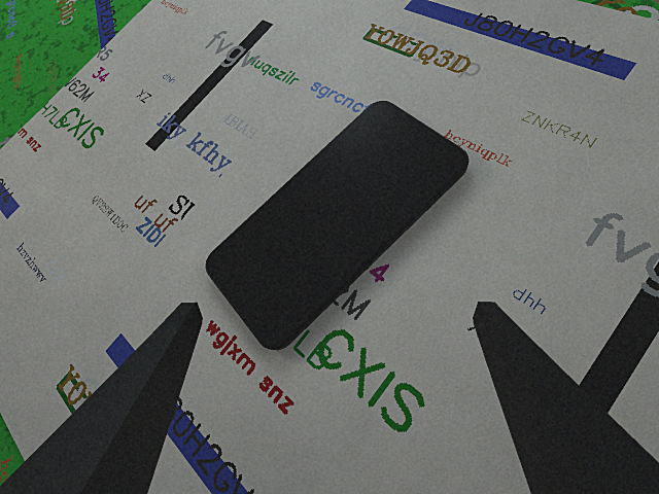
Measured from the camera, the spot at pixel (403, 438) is 0.16 metres away.
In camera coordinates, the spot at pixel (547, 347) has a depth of 0.16 metres.
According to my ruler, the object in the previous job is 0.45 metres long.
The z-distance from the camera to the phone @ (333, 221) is 0.2 metres.
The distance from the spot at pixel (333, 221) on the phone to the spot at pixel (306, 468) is 0.13 metres.
